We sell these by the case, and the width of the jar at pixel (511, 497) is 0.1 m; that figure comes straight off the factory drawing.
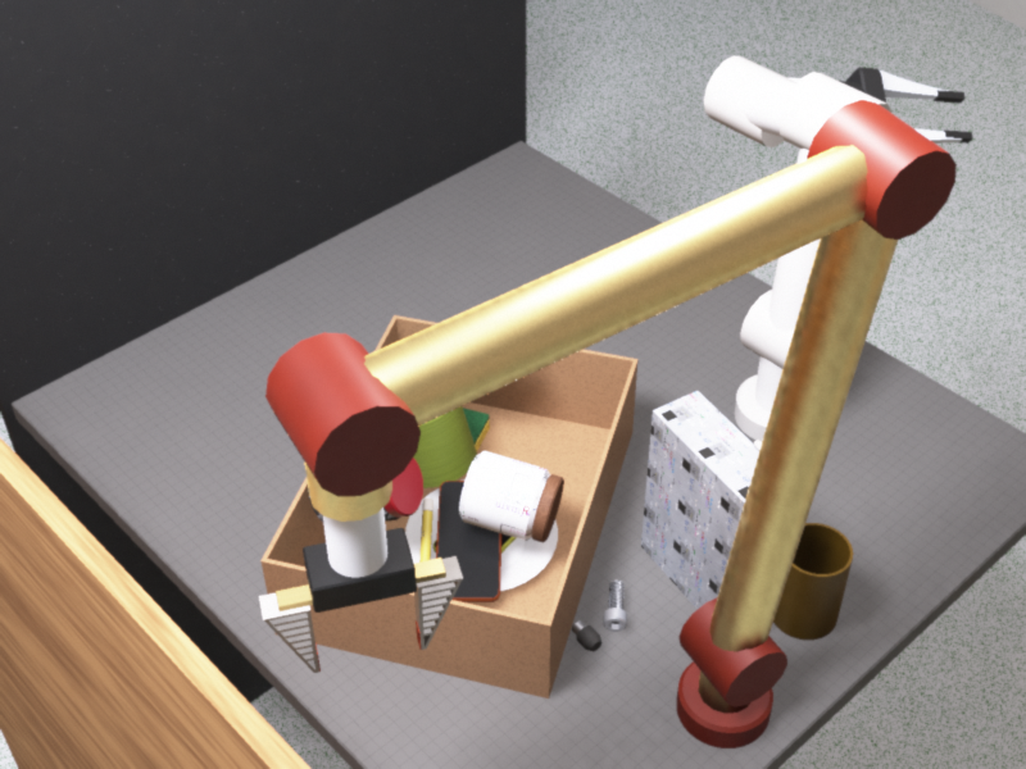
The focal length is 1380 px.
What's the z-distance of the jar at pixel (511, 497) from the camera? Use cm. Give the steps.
Physical span: about 10.0 cm (your figure)
Edges: (464, 483), (556, 511)
Span in pixels = sqrt((556 - 464)^2 + (511 - 483)^2) = 96 px
Depth = focal length * physical span / span in pixels = 1380 * 10.0 / 96 = 143.8 cm
